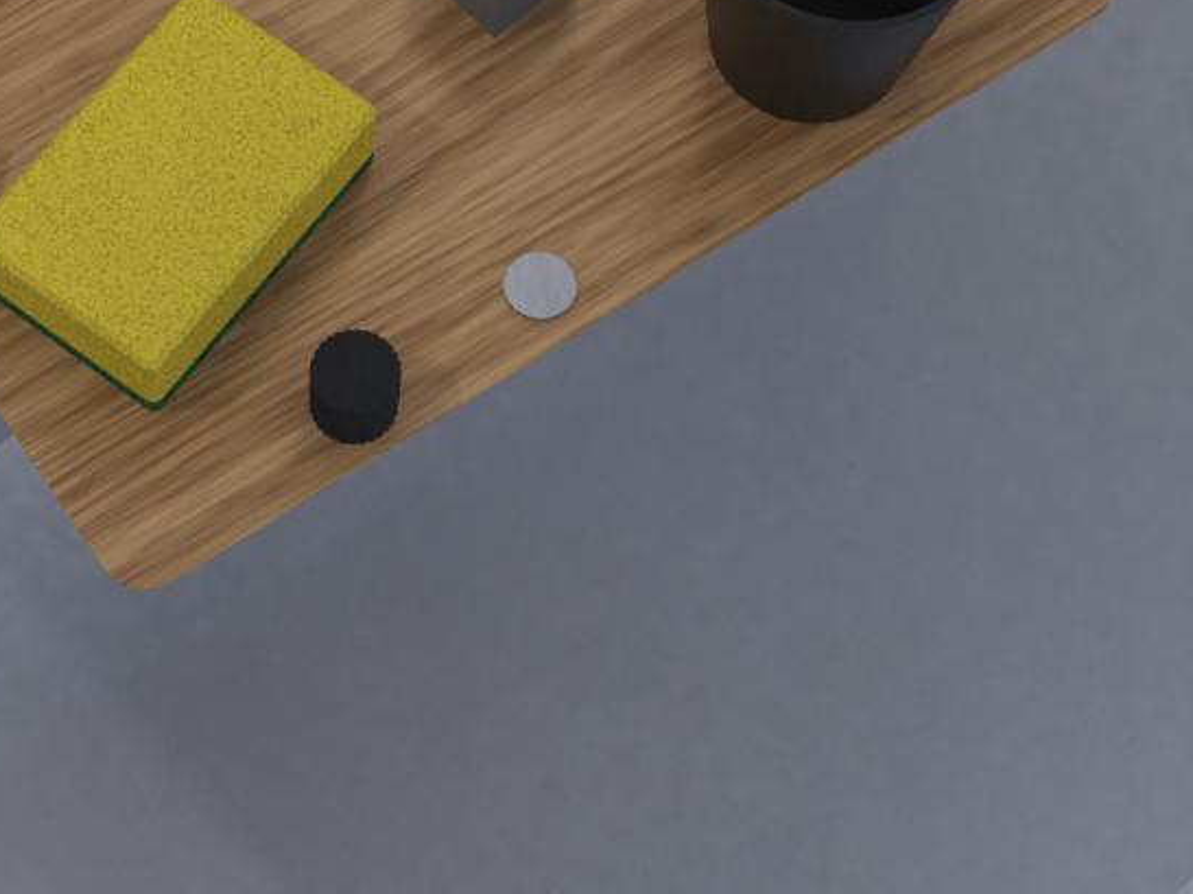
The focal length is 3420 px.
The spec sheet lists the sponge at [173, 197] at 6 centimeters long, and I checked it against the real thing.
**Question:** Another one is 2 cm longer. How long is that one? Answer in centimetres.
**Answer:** Going by the figure you gave, it's 8 cm.

